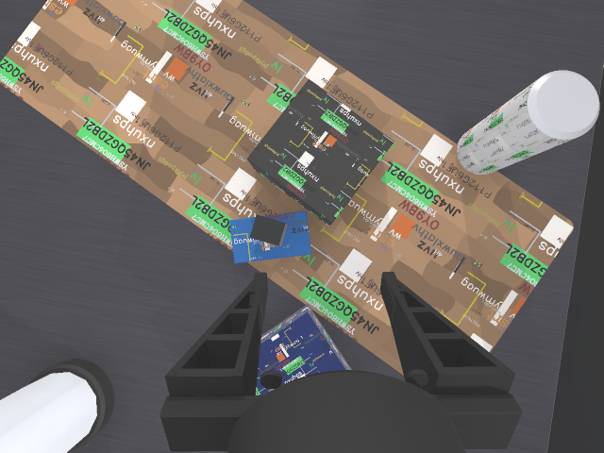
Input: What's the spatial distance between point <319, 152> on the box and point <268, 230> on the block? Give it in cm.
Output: ~9.1 centimeters.
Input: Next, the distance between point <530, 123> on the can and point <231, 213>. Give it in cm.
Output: ~29.1 centimeters.
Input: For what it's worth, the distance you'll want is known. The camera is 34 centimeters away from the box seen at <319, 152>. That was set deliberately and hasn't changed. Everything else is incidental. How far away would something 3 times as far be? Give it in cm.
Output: 102 centimeters.
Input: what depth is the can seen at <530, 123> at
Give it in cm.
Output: ~26.2 centimeters.
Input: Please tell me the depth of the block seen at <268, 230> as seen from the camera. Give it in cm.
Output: ~33.4 centimeters.
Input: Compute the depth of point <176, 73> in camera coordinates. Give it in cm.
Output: ~40.5 centimeters.
